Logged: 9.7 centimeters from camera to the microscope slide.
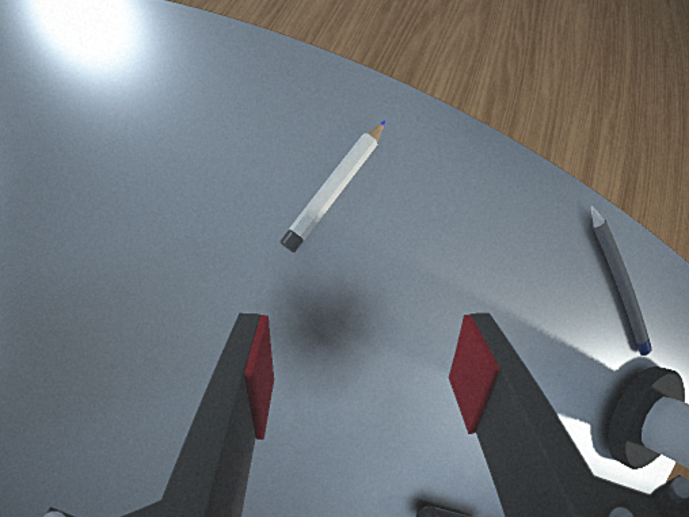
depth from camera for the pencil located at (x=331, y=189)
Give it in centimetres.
About 20.6 centimeters from the camera.
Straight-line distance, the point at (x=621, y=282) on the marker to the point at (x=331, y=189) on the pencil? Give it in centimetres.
That's roughly 22.2 centimeters.
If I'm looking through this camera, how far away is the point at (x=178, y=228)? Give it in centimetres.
Roughly 20.9 centimeters.
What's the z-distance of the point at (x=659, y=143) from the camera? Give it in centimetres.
102.3 centimeters from the camera.
